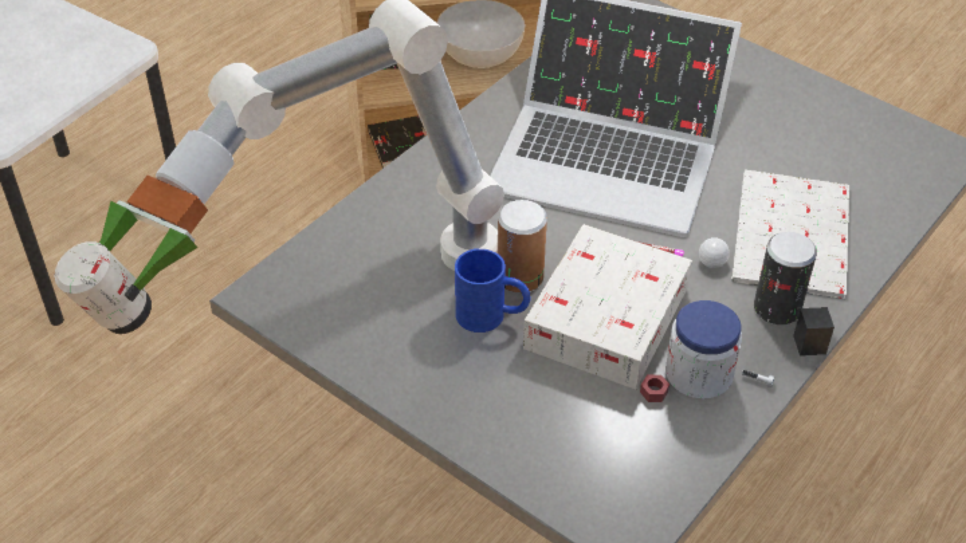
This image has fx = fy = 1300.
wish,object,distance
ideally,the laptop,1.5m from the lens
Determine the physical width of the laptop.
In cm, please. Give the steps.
Distance from the camera: about 203.5 cm
Edge pixels: (526, 88), (717, 131)
Apparent span = sqrt((717 - 526)^2 + (131 - 88)^2) = 196 px
Physical span = distance from the camera * apparent span / focal length = 203.5 * 196 / 1300 = 30.7 cm
